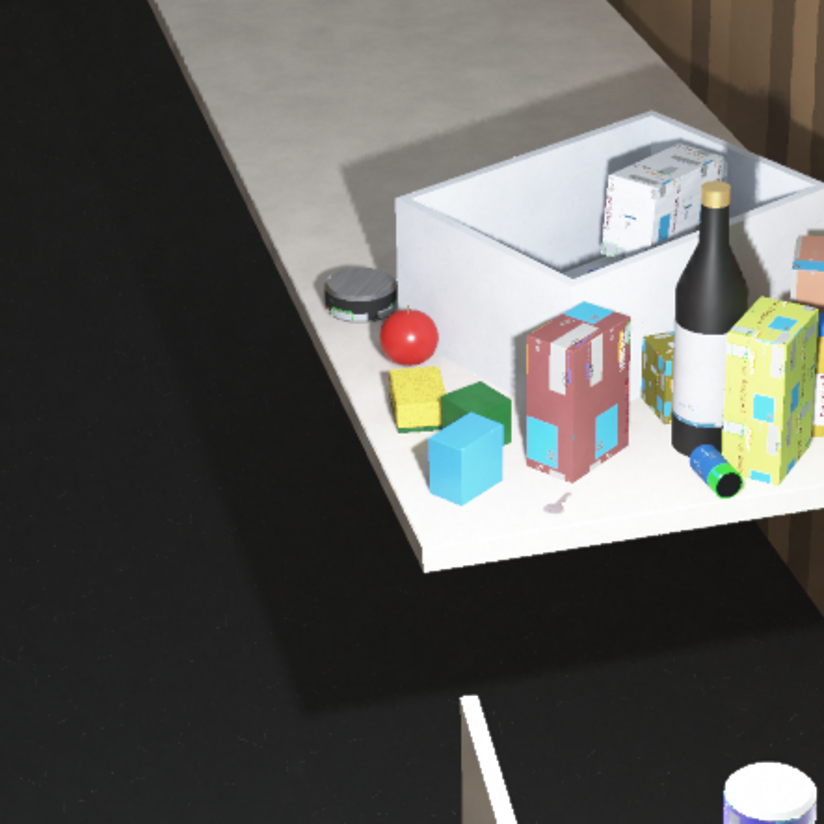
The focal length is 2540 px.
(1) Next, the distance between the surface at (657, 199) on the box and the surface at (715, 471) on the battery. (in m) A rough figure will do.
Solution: My estimate is 0.4 metres.
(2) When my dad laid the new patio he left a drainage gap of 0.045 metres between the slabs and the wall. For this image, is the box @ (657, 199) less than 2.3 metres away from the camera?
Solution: No.
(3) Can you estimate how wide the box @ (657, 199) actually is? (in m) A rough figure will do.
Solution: Probably around 0.1 metres.
